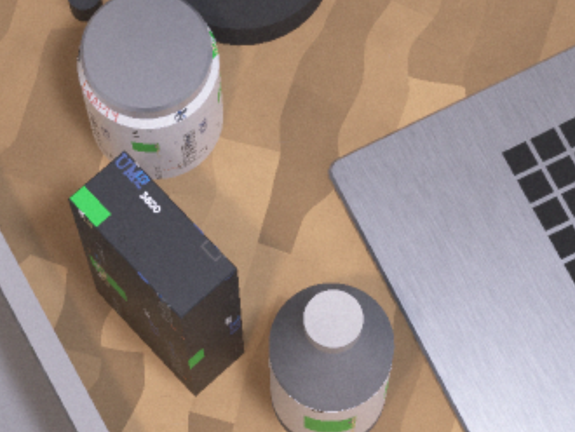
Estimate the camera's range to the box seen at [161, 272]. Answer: 114.6 cm
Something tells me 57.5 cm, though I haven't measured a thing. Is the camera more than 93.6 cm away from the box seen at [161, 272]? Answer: yes
